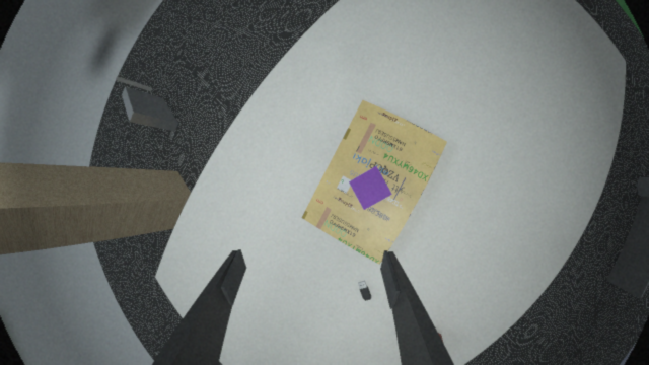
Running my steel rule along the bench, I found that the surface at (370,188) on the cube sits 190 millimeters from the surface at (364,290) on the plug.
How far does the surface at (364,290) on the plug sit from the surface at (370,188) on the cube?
190 millimeters.
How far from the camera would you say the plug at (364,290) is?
344 millimeters.
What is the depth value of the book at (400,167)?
315 millimeters.
